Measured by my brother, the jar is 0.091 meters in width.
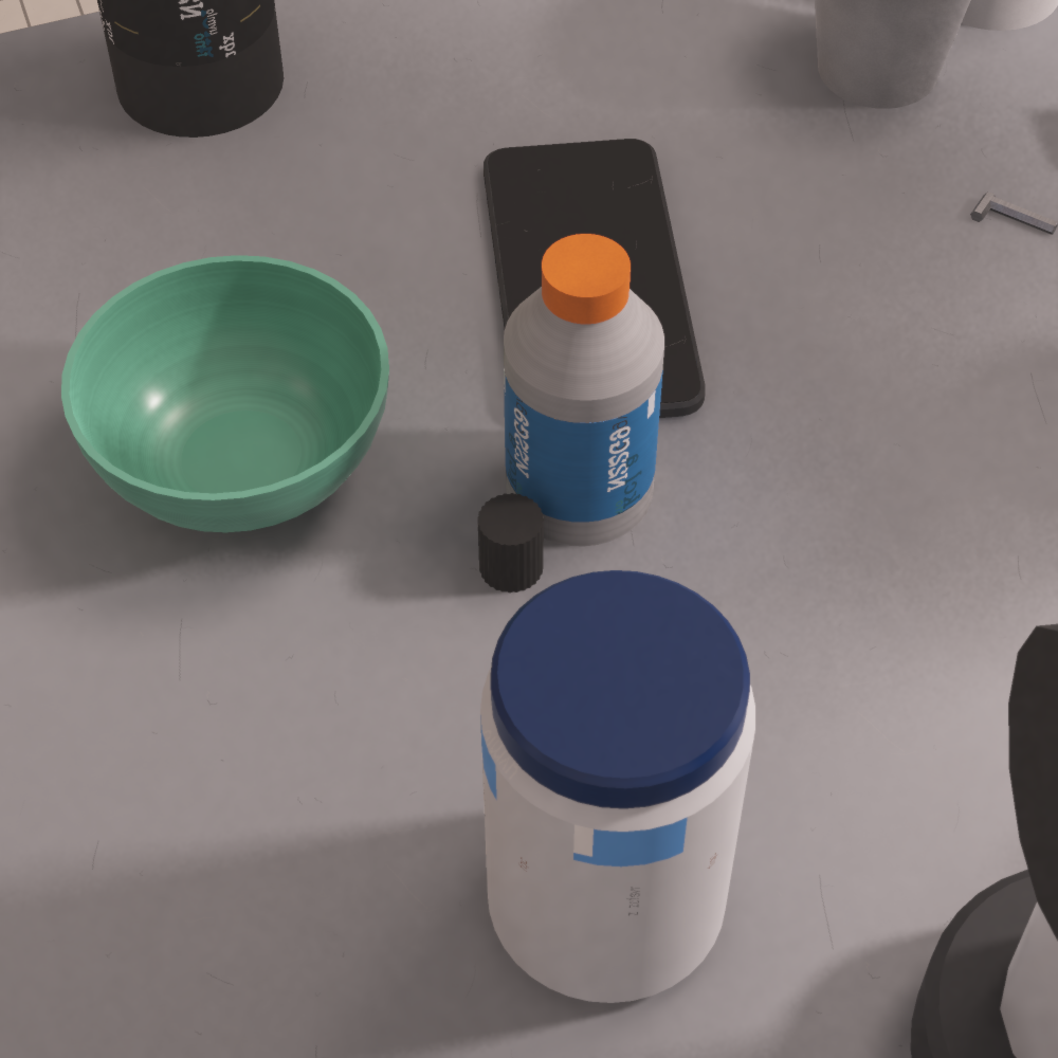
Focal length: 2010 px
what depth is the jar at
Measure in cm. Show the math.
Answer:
Actual size = 9.1 cm (your figure)
Edges: (484, 786), (745, 786)
Apparent size = 745 - 484 = 261 px
Depth = focal length * actual size / apparent size = 2010 * 9.1 / 261 = 70.1 cm
